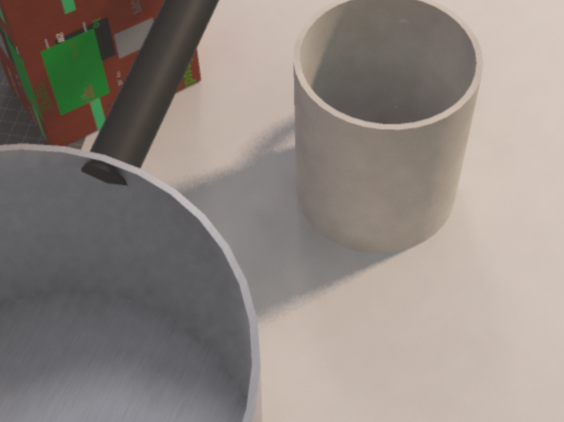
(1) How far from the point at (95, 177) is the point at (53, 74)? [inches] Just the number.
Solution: 4.7
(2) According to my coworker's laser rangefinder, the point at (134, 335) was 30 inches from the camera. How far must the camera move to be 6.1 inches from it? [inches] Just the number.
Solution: 23.9
